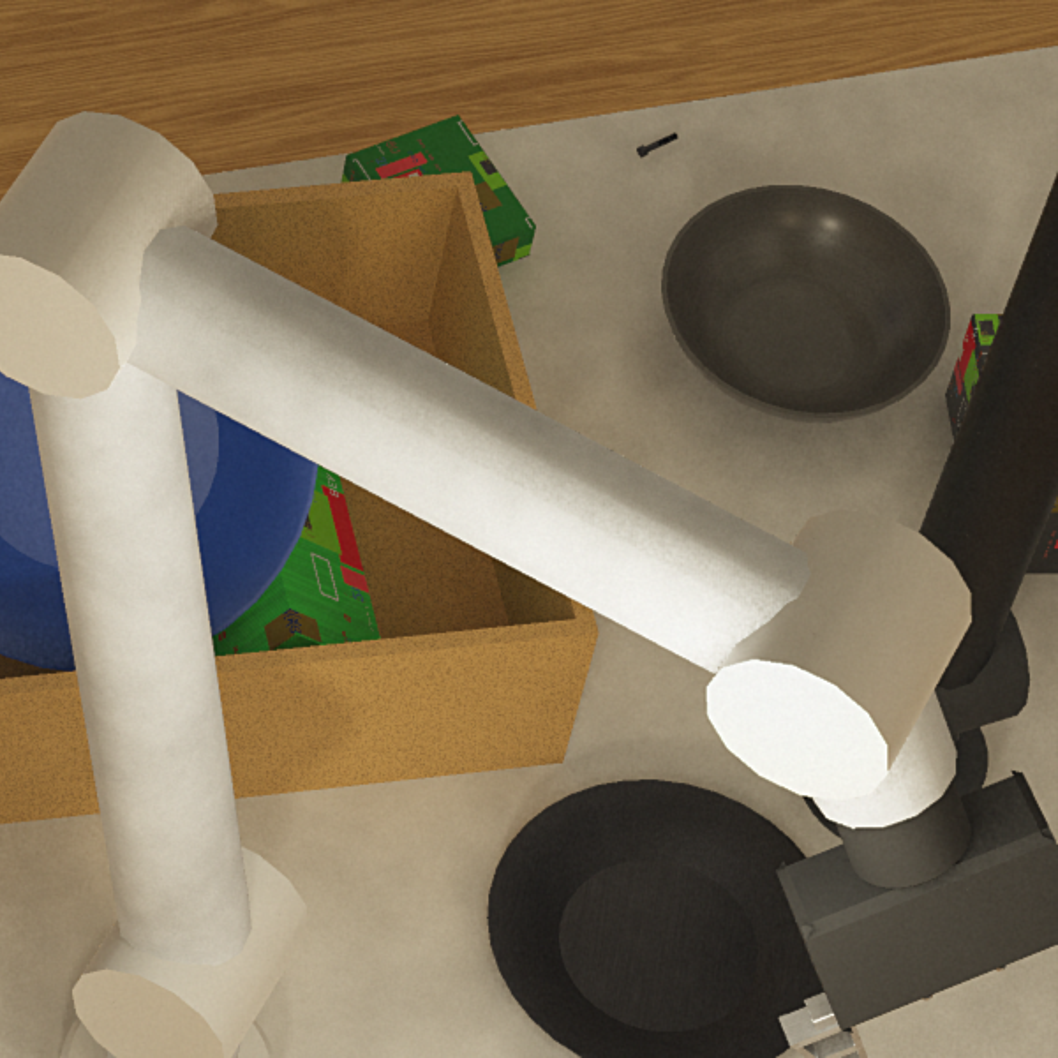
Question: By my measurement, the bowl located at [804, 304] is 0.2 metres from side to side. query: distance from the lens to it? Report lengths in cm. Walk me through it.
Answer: Actual size = 20.0 cm (your figure)
Edges: (663, 304), (949, 304)
Size in pixels = 949 - 663 = 286 px
Focal length ≈ 6220 px
Depth = focal length * actual size / size in pixels = 6220 * 20.0 / 286 = 435.0 cm
